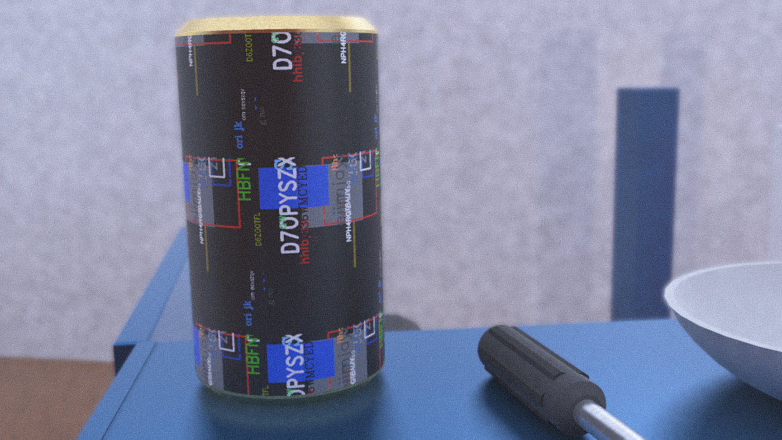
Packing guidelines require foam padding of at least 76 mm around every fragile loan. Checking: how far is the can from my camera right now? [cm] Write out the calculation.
Actual size ≈ 6.3 cm
Endpoints: (185, 213), (381, 207)
Size in the image = √((381 - 185)² + (213 - 207)²) = 196 px
Focal length ≈ 860 px
Distance from the camera = focal length · actual size / size in the image = 860 · 6.3 / 196 = 27.6 cm
